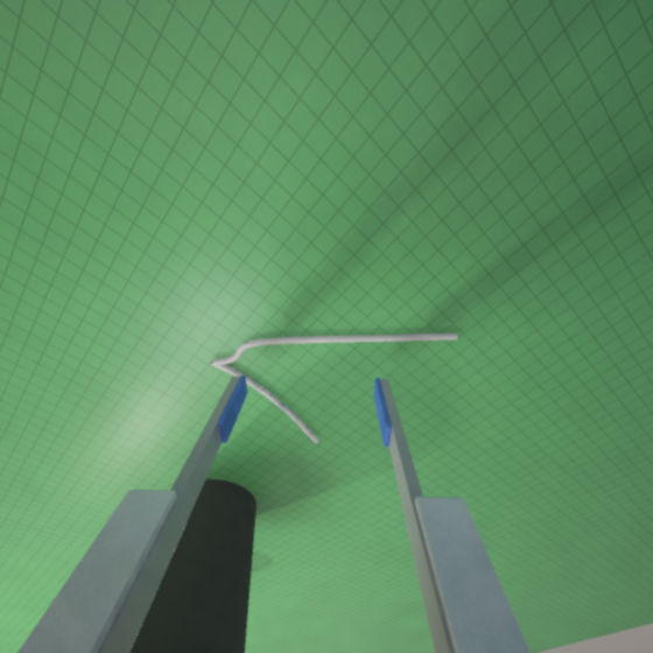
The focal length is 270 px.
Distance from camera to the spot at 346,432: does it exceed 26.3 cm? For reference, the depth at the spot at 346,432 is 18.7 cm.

no

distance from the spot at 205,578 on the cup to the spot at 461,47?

27.7 cm

